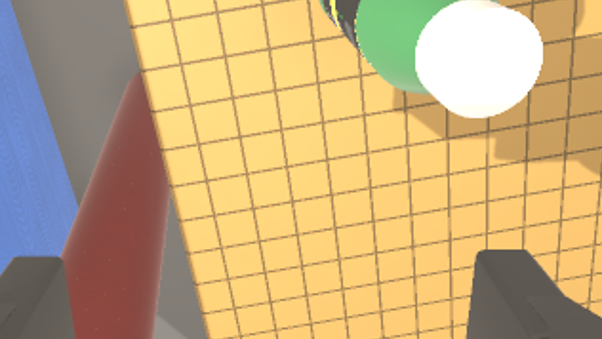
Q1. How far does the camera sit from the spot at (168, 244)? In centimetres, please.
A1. Approx. 106 centimetres

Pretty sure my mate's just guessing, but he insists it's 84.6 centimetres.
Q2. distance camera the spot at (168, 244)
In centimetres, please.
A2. Approx. 106 centimetres

